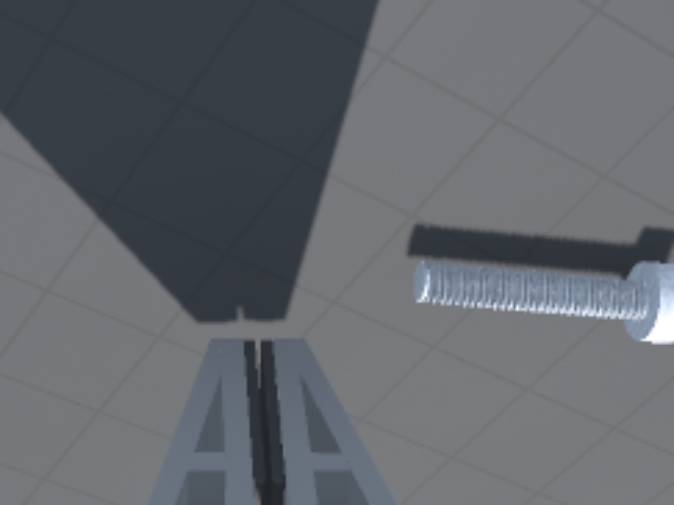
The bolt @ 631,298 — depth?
about 18.5 cm
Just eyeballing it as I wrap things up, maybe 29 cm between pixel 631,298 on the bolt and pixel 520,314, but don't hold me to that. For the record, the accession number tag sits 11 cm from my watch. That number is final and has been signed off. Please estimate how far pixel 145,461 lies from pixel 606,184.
about 8.5 cm
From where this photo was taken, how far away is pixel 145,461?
about 20.7 cm
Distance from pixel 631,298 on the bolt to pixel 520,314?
about 1.7 cm
